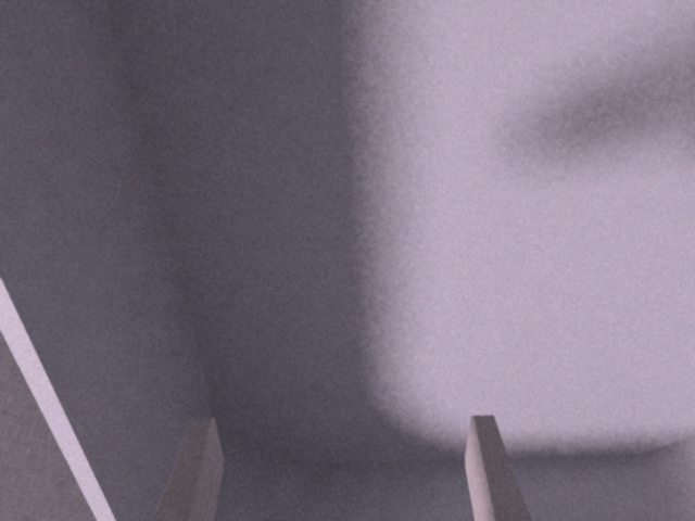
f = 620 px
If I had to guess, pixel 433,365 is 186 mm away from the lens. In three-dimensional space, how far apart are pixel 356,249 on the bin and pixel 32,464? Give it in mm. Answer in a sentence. The direct distance between pixel 356,249 on the bin and pixel 32,464 works out to 197 mm.
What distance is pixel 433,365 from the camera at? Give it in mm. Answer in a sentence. Along the camera's viewing axis, pixel 433,365 is 246 mm out.
